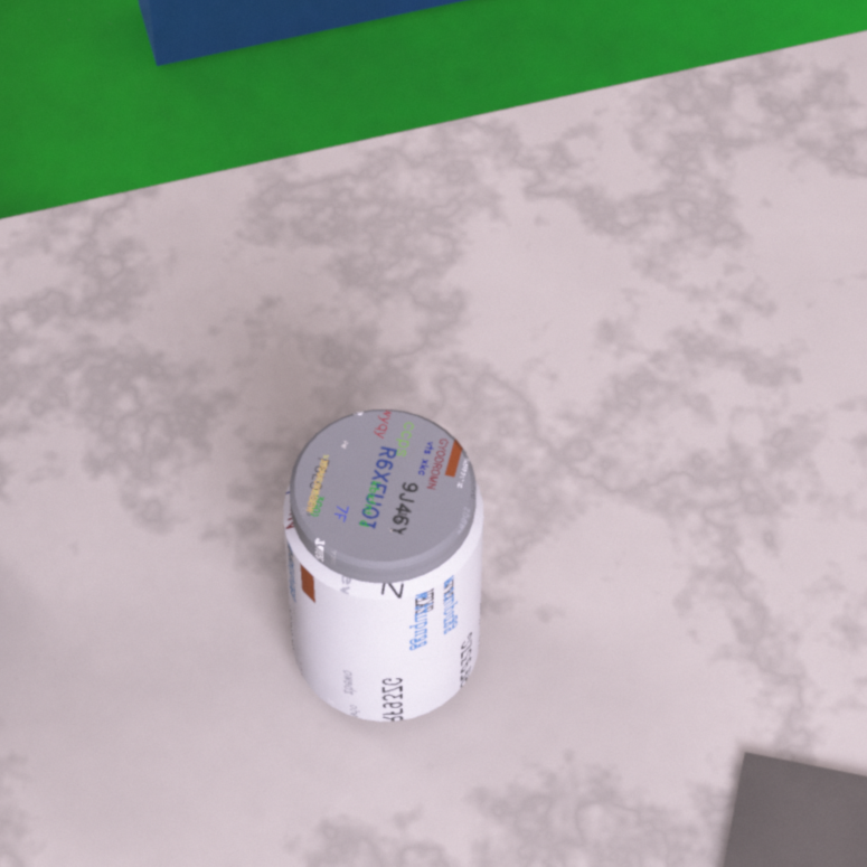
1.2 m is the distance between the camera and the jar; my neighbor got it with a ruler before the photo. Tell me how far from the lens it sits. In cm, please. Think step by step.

Depth ≈ 120.0 cm (your figure)
So the depth is 120.0 cm.
